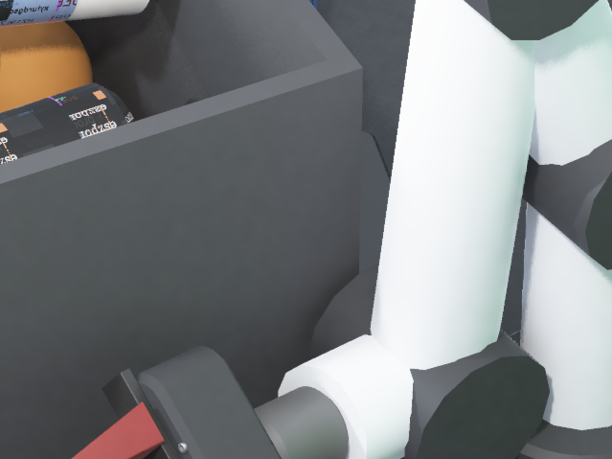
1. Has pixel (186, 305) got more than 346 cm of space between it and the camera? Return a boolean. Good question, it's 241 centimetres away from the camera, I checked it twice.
False.
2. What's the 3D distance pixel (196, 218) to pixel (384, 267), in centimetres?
9 cm.
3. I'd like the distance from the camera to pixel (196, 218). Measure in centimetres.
238 cm.
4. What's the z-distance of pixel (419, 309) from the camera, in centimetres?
237 cm.
